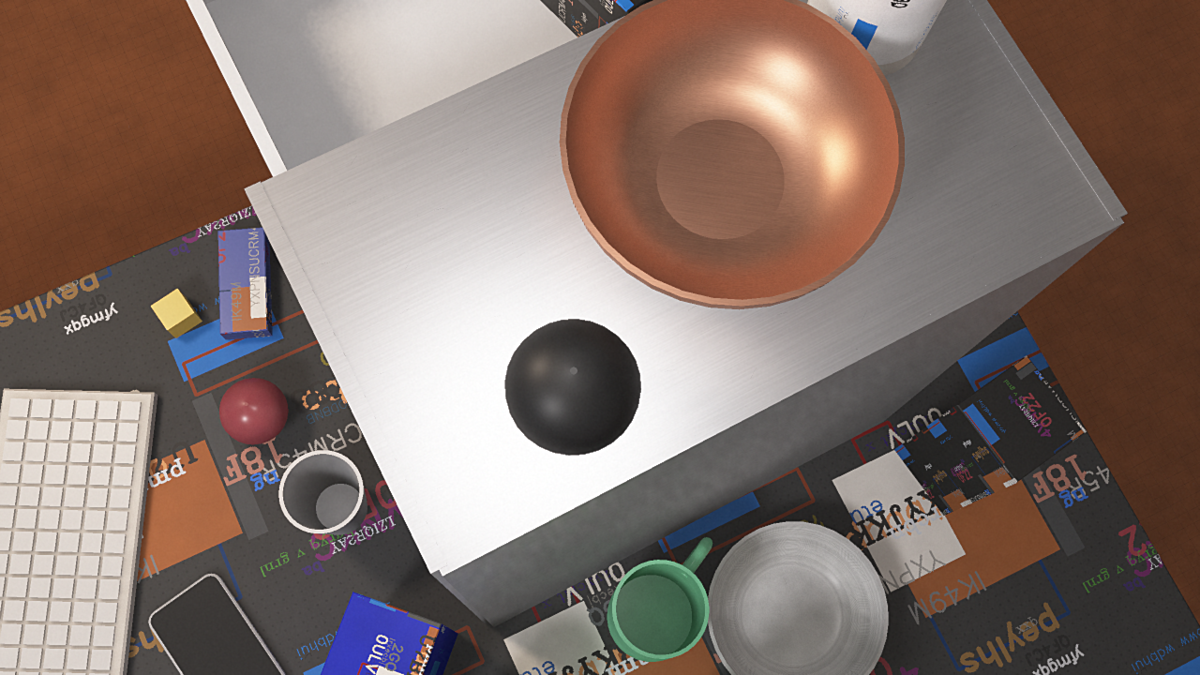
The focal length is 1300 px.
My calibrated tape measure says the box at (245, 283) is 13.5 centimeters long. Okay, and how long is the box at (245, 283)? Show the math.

Actual size = 13.5 cm (as stated)
There's nothing to calculate: the length is 13.5 cm.
